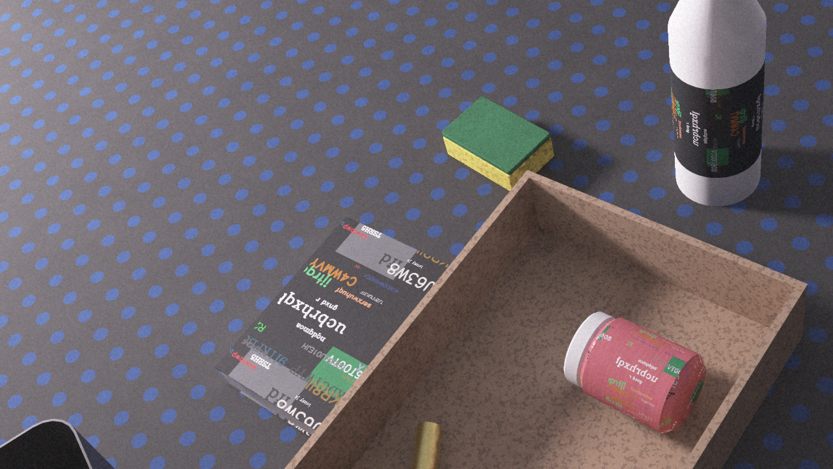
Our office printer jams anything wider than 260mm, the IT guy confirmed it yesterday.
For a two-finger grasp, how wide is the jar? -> My estimate is 66mm.
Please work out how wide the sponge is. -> About 68mm across.
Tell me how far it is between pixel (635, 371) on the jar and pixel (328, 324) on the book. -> Looks like 282mm.
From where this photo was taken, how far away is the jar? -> About 813mm from the camera.
